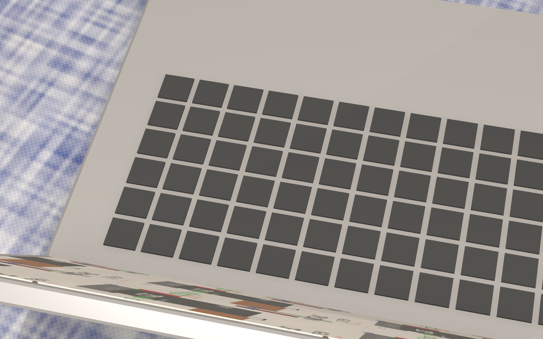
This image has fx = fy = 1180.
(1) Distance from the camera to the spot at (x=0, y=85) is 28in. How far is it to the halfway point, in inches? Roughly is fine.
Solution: 14in
